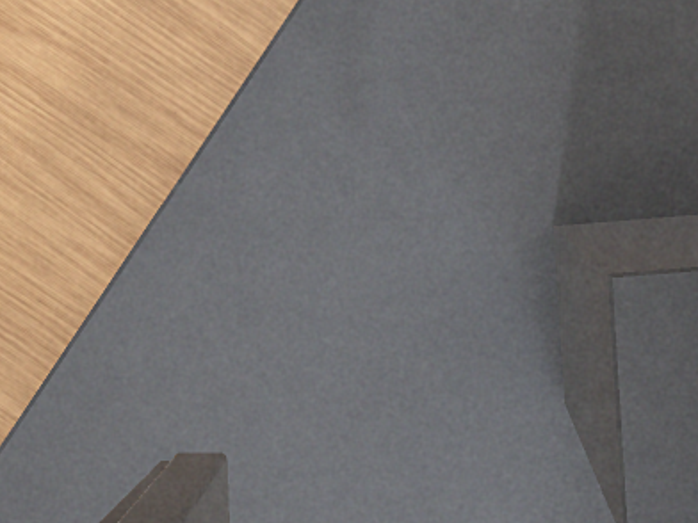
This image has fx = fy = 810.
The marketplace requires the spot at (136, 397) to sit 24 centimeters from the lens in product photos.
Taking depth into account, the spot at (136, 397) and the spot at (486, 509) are 12.3 centimeters apart.
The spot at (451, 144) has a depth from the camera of 25.9 centimeters.
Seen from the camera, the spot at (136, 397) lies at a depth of 28.5 centimeters.
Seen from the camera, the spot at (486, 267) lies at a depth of 26.4 centimeters.
